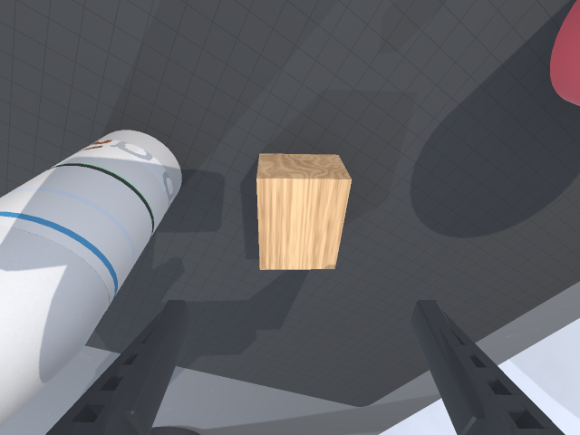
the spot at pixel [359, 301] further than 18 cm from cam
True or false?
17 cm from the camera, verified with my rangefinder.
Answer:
False
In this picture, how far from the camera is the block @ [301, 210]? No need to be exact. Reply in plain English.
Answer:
The block @ [301, 210] sits 10 cm from the camera.
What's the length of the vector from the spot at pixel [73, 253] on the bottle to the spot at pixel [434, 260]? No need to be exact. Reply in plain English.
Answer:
Straight-line distance, the spot at pixel [73, 253] on the bottle to the spot at pixel [434, 260]: 16 cm.
